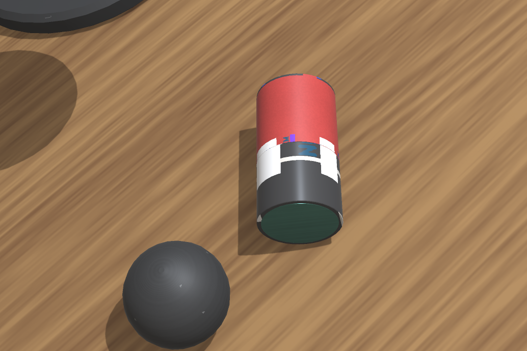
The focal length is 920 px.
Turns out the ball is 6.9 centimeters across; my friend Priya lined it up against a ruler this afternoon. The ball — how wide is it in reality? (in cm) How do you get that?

Real size ≈ 6.9 cm (as stated)
Answer: 6.9 cm
